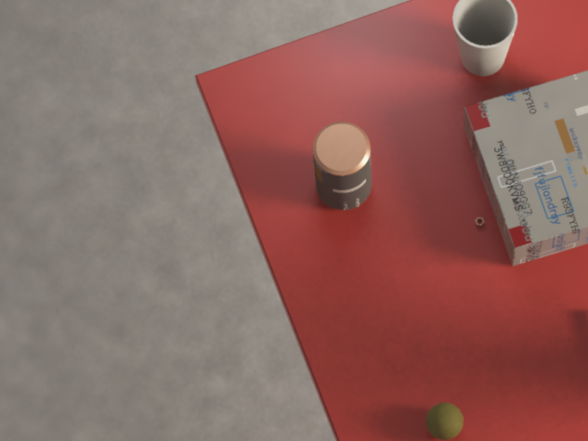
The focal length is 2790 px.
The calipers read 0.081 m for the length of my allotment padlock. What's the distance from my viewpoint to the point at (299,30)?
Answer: 4.35 m
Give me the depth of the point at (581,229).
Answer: 3.21 m
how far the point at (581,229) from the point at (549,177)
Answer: 0.07 m
